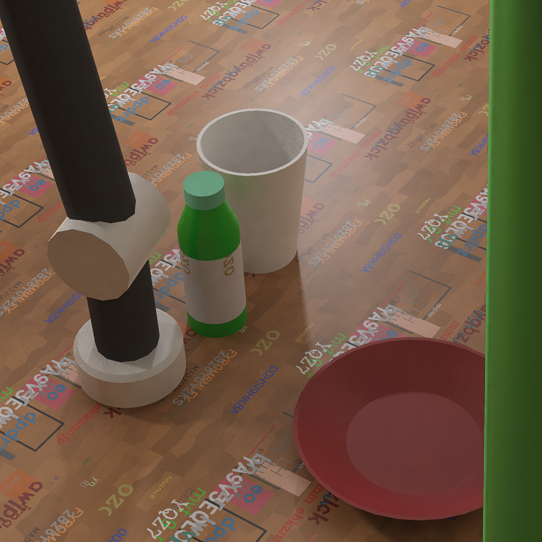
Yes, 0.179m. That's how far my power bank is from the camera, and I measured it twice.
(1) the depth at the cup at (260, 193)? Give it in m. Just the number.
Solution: 1.081
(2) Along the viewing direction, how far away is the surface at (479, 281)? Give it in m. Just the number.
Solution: 1.131
